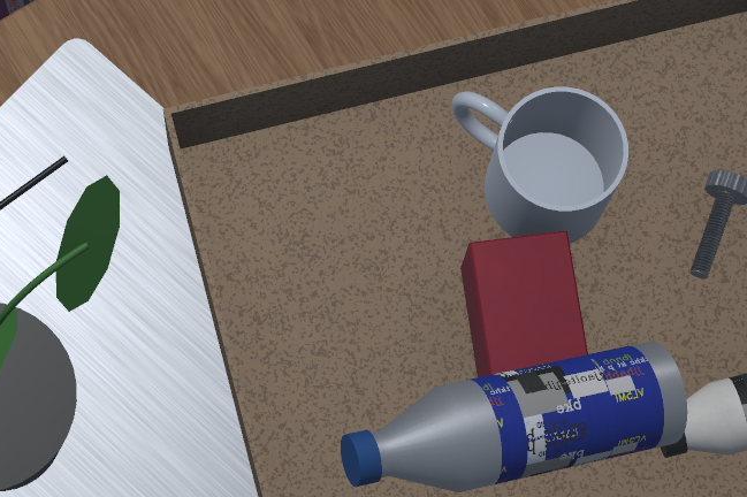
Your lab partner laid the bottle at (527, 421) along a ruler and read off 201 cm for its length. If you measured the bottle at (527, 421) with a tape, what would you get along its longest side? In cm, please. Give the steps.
201 cm can't be right, so I'll go by the picture.
Distance from the camera ≈ 121.0 cm
Opposite edges: (343, 462), (684, 387)
Span in pixels = sqrt((684 - 343)^2 + (462 - 387)^2) = 349 px
Focal length ≈ 2140 px
Real span = distance from the camera * span in pixels / focal length = 121.0 * 349 / 2140 = 19.7 cm
